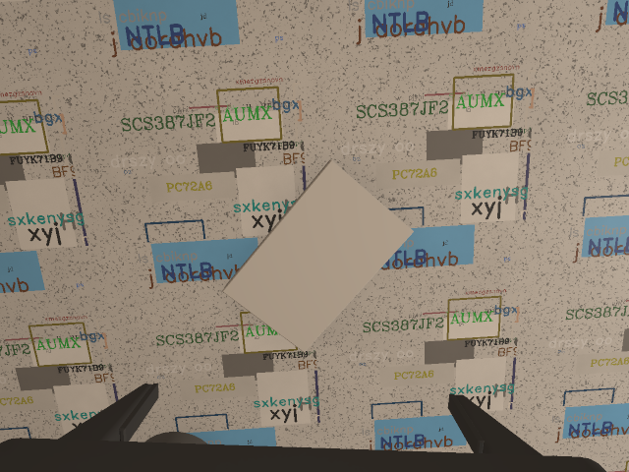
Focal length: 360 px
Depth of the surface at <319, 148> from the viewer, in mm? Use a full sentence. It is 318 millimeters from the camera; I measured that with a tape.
In camera coordinates, the surface at <319, 148> has a depth of 318 millimeters.
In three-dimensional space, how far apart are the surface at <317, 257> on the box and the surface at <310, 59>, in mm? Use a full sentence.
In the real scene, the surface at <317, 257> on the box and the surface at <310, 59> are separated by 167 millimeters, point to point.
